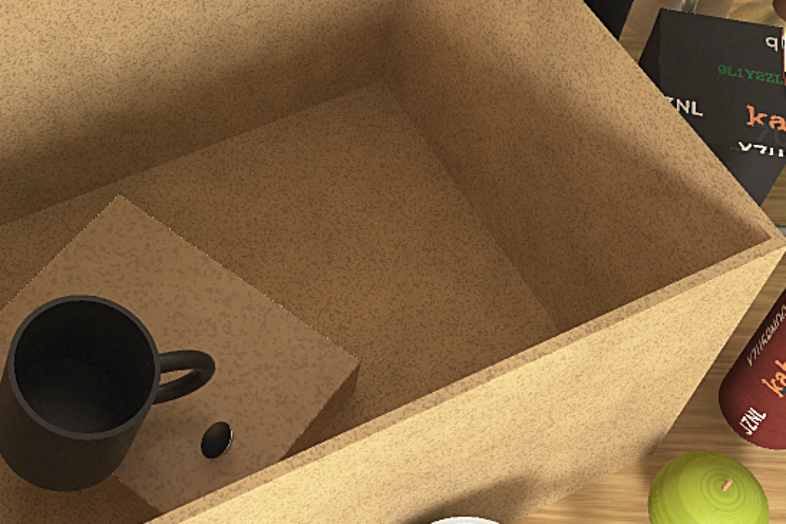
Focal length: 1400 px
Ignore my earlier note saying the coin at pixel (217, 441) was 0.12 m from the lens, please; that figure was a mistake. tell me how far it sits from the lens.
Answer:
0.73 m
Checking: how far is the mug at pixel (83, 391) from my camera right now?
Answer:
0.74 m
